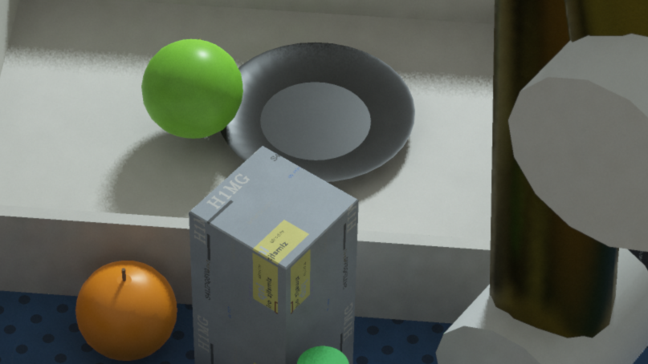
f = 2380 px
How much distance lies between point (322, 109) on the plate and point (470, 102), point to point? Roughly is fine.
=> ~0.1 metres.
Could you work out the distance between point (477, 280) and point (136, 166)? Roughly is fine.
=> ~0.3 metres.
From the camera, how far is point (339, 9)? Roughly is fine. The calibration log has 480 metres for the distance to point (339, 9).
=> Roughly 1.8 metres. The 480 metres figure must have the wrong number or unit.
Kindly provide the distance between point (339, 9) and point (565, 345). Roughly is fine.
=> ~0.5 metres.
